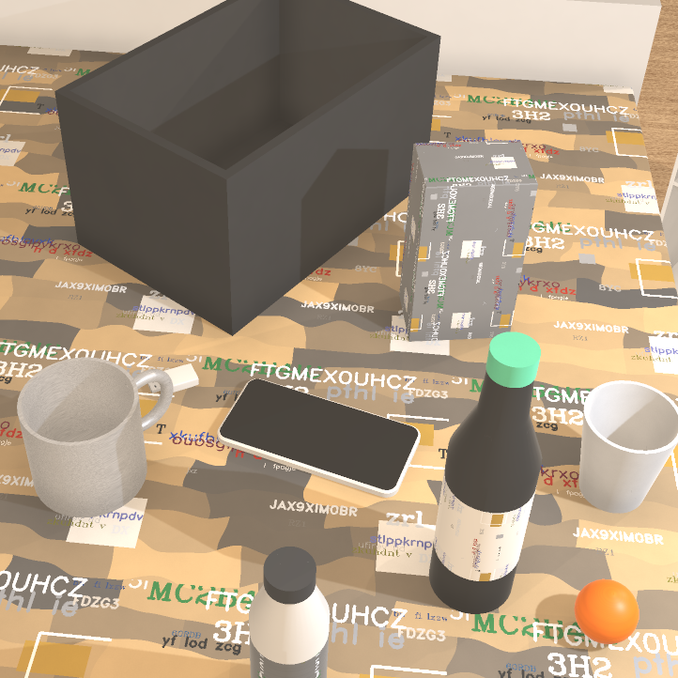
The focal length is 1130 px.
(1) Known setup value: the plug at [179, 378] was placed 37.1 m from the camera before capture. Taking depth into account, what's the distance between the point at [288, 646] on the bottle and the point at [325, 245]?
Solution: 18.9 inches
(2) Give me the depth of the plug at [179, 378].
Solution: About 37.1 inches, going by the photo. Is 37.1 m a typo?
